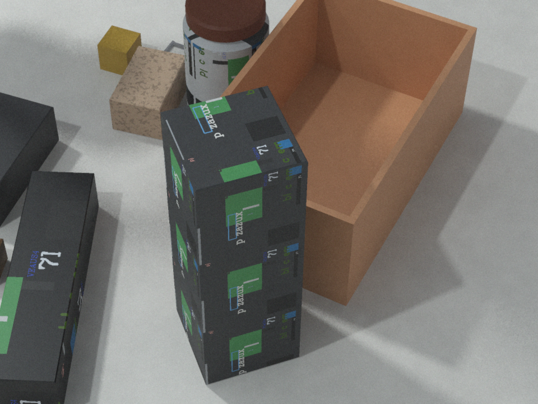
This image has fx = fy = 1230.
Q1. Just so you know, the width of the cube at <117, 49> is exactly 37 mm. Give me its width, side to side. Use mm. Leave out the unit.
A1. 37

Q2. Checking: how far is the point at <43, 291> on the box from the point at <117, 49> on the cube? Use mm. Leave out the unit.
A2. 313

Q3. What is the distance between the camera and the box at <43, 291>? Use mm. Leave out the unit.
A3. 1009

